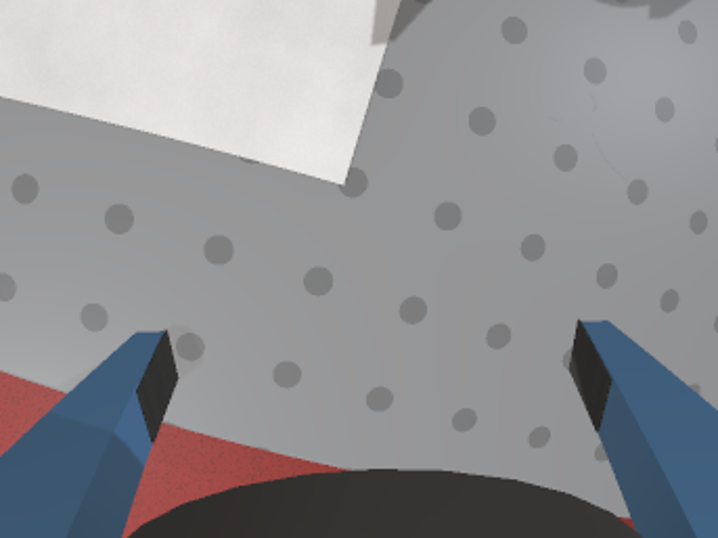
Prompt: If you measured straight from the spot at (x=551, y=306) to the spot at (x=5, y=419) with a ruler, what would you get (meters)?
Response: 1.11

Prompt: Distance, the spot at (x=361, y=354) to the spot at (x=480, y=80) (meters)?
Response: 0.11

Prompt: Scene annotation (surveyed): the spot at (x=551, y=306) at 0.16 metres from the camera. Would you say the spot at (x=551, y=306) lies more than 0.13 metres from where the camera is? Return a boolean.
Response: True

